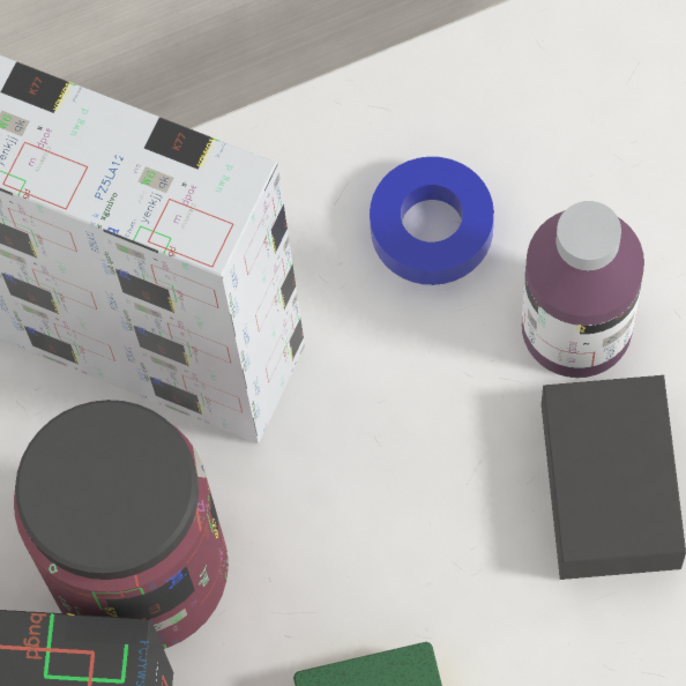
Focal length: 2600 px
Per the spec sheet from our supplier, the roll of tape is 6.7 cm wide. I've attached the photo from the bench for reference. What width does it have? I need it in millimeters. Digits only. 67
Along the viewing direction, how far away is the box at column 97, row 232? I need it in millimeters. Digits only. 1187
